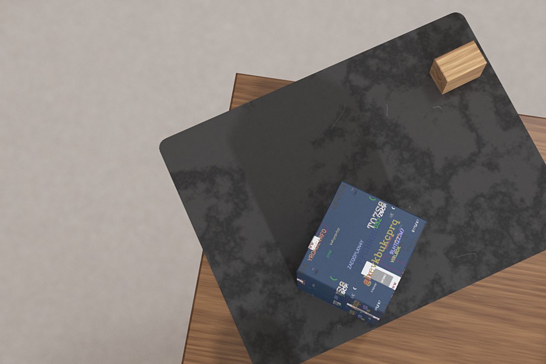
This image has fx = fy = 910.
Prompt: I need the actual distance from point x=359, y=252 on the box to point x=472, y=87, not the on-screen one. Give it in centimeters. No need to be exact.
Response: 22

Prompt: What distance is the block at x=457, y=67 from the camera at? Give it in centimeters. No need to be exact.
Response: 78

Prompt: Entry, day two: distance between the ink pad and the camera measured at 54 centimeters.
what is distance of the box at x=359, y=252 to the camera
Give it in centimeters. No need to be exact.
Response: 68

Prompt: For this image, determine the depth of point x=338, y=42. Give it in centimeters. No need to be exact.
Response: 161

